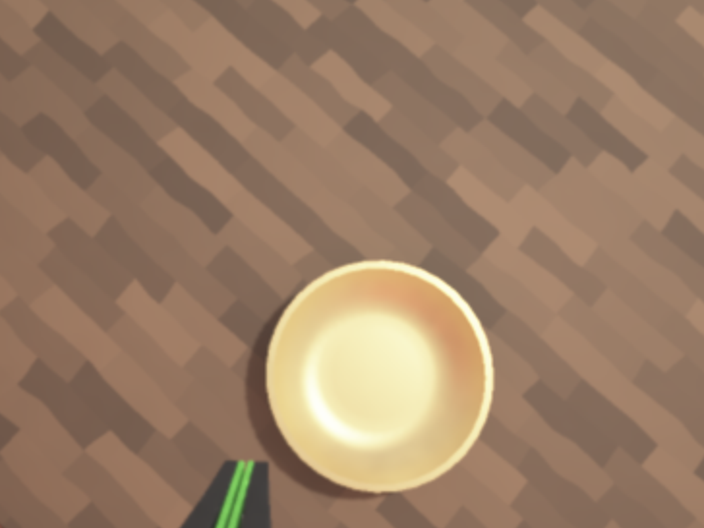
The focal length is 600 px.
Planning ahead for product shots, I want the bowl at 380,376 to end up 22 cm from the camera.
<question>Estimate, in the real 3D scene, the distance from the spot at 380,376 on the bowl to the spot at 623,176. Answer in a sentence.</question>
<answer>I get 16.6 cm.</answer>
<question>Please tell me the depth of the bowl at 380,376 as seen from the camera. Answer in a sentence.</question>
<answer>The depth is 28.8 cm.</answer>
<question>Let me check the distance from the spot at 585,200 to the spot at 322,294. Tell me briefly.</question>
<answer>14.7 cm</answer>
